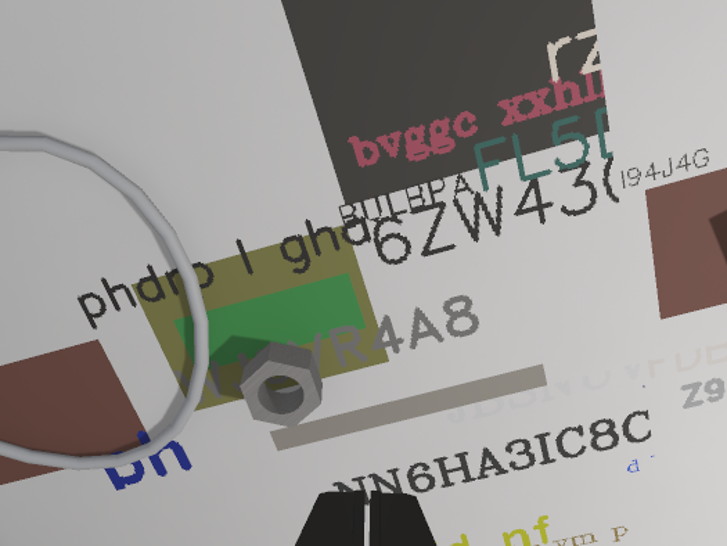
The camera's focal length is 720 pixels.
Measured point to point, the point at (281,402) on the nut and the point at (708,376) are 16 centimeters apart.
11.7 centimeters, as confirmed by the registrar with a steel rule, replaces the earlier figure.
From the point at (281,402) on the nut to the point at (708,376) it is 11.7 centimeters.
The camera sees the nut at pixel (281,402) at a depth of 19.2 centimeters.
